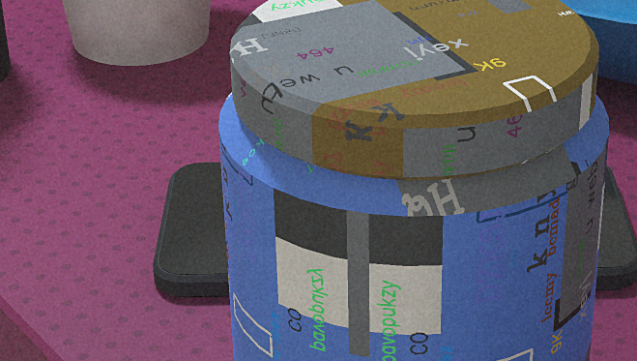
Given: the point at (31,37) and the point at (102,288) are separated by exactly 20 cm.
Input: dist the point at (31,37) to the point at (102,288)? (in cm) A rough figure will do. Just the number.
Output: 20
